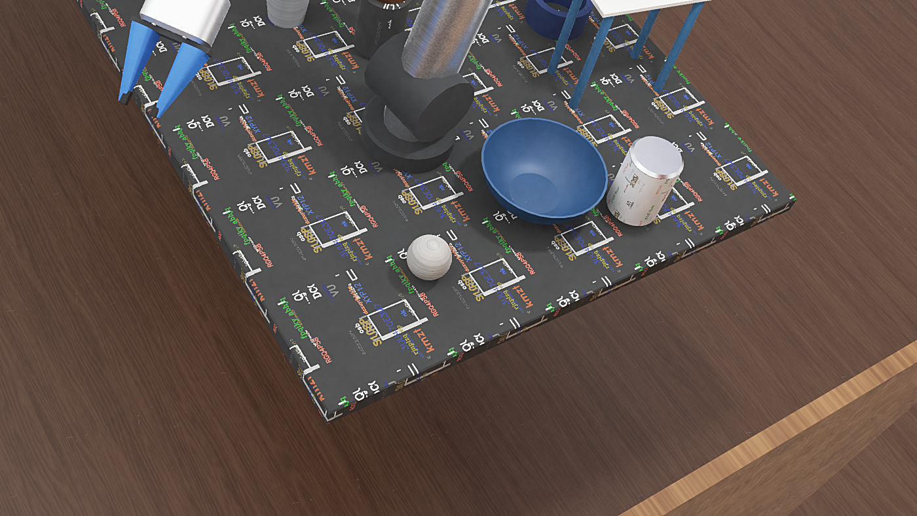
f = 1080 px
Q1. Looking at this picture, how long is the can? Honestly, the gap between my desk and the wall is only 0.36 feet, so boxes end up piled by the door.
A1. 0.4 feet

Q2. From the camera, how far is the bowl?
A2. 4.9 feet

